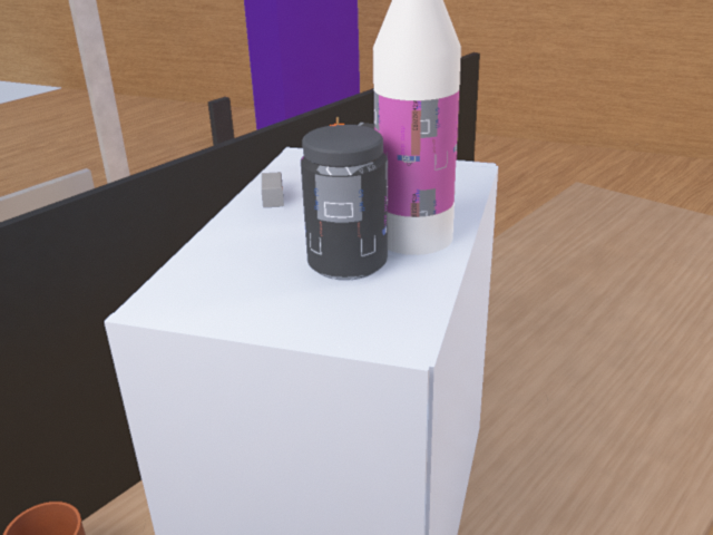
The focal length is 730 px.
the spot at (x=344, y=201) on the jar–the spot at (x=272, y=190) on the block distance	0.2 m.
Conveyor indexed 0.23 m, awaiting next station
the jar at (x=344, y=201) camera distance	0.61 m.
